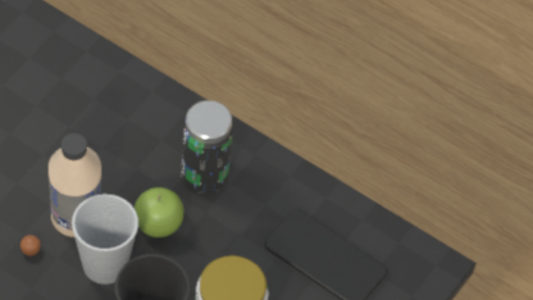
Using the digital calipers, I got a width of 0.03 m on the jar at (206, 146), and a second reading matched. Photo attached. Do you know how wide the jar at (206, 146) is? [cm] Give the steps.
Actual size ≈ 3.0 cm (from the question)
So the width is 3.0 cm.
